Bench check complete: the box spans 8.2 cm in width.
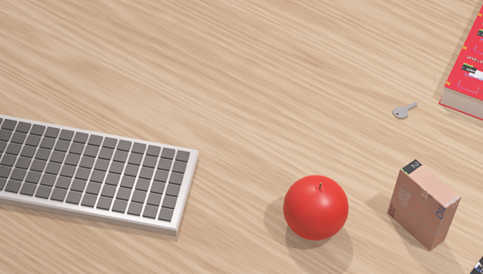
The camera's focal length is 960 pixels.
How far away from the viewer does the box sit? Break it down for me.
Physical size = 8.2 cm (your figure)
Edge pixels: (396, 182), (449, 227)
Size in the image = √((449 − 396)² + (227 − 182)²) = 70 px
Distance = focal length × physical size / size in the image = 960 × 8.2 / 70 = 112.5 cm
